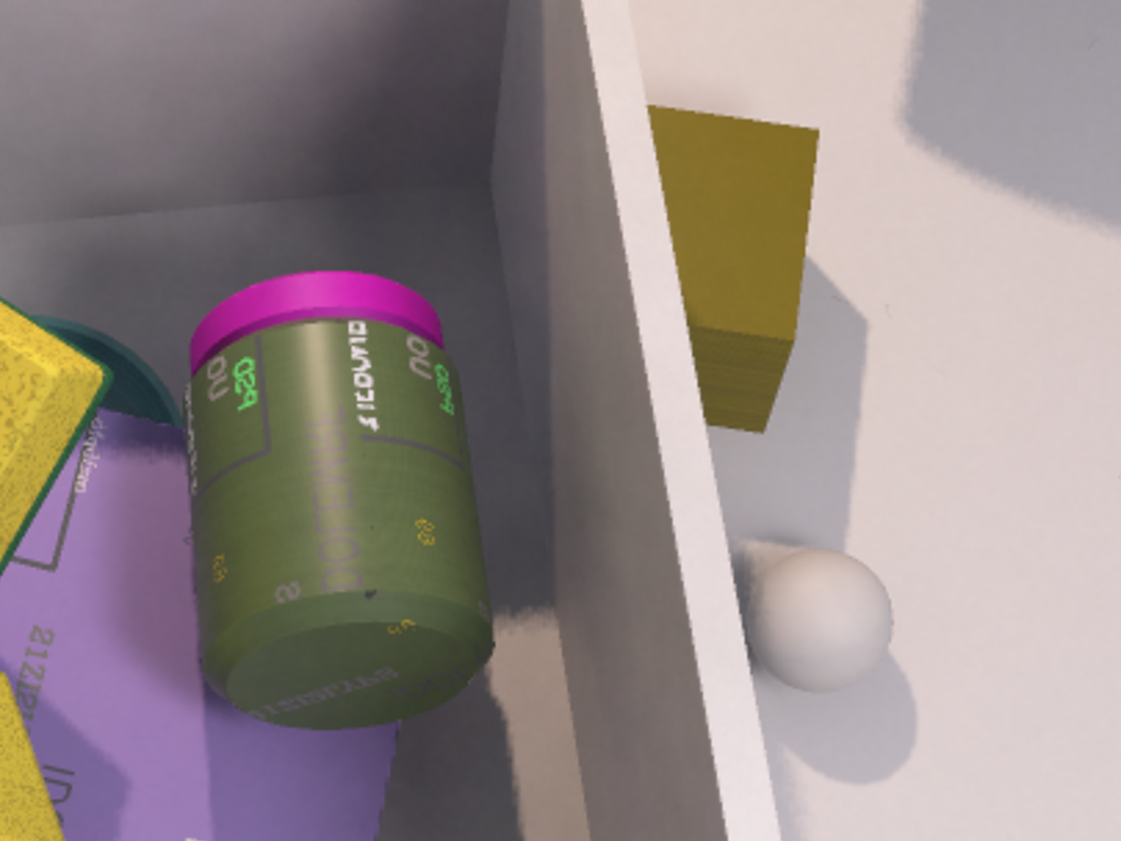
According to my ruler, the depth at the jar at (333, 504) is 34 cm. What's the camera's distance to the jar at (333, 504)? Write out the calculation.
Distance ≈ 34.0 cm (your figure)
No estimate is needed, so the answer is 34.0 cm.
